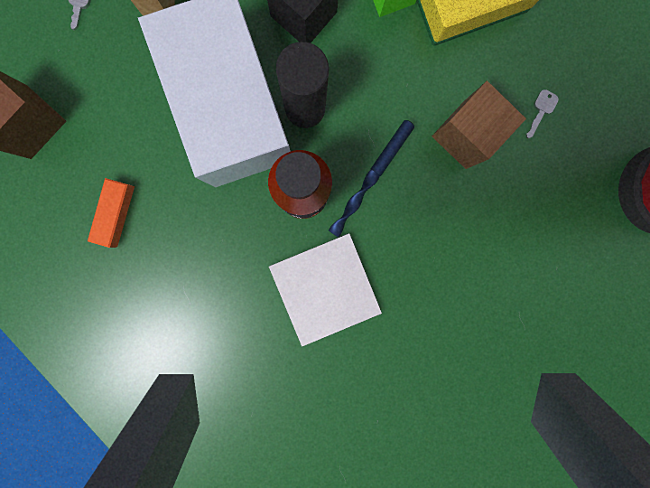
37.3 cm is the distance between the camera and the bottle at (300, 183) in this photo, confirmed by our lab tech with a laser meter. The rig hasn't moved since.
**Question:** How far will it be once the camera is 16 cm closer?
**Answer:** That would be 21.3 cm.

